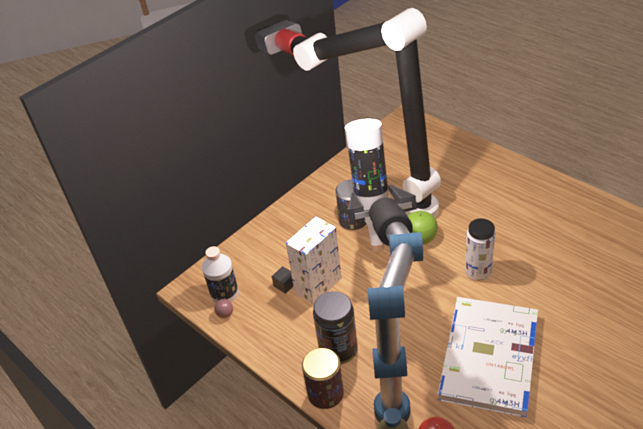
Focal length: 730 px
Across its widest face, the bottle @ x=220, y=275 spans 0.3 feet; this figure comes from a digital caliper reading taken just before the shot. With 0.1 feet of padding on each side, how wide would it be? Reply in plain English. That would be 0.5 feet.
